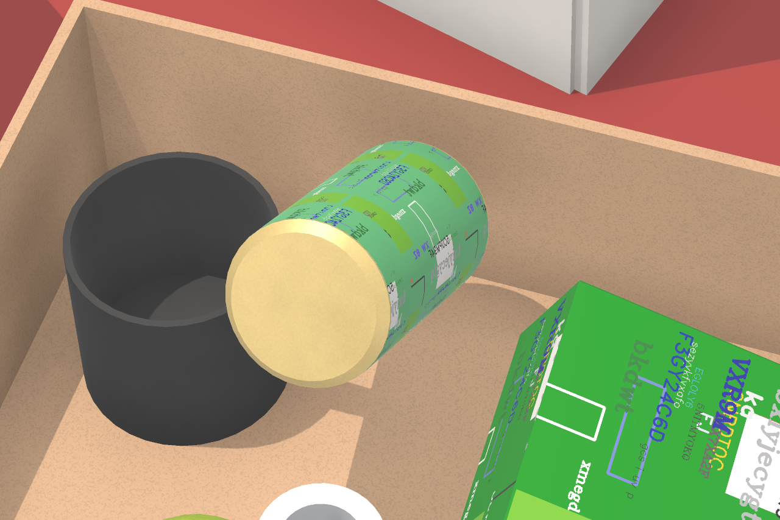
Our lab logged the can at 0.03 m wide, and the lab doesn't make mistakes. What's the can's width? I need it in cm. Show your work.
Real size = 3.0 cm (given)
Answer: 3.0 cm
